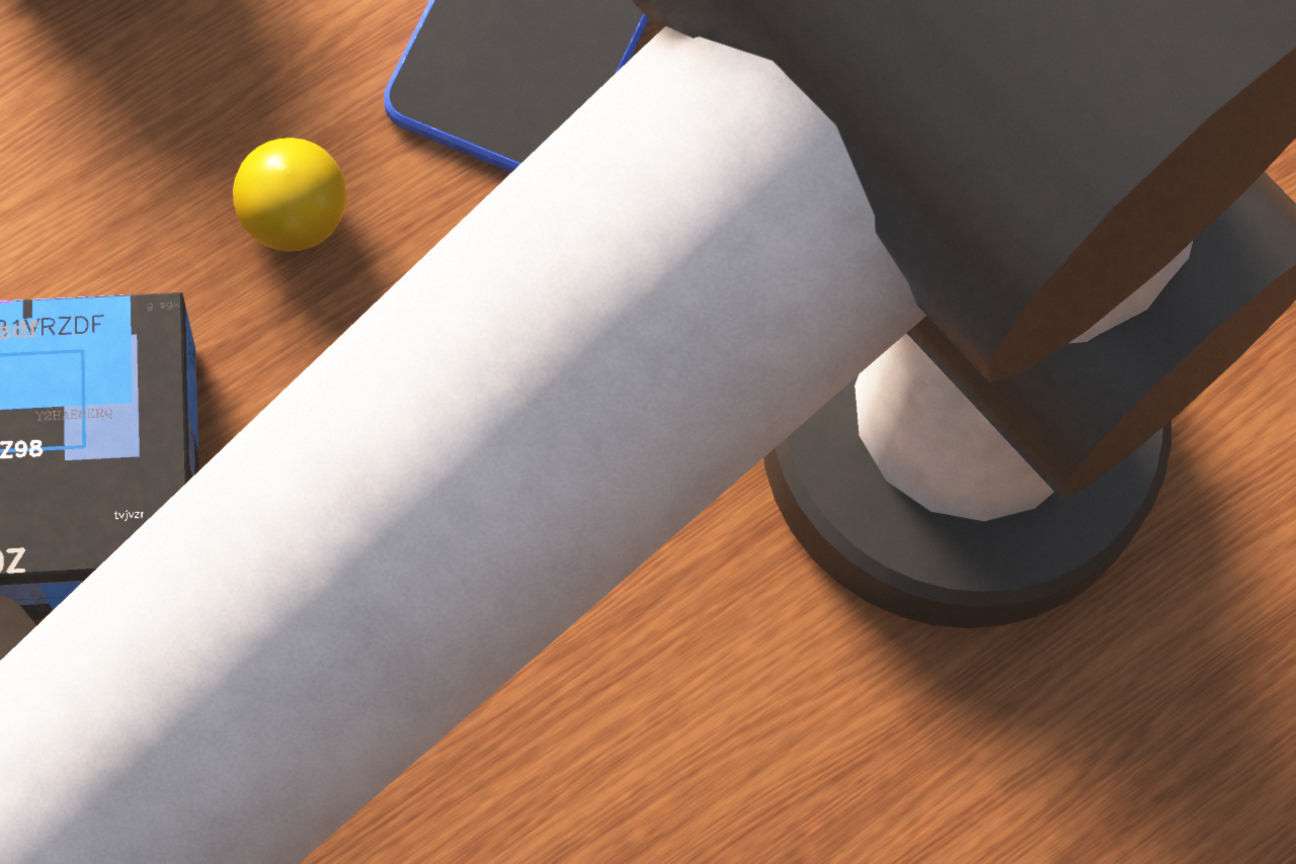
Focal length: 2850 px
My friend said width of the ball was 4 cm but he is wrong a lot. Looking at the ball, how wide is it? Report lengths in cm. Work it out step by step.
Depth ≈ 99.4 cm
Edges: (249, 154), (329, 234)
Span in the image = √((329 - 249)² + (234 - 154)²) = 113 px
Actual span = depth × span in the image / focal length = 99.4 × 113 / 2850 = 3.9 cm
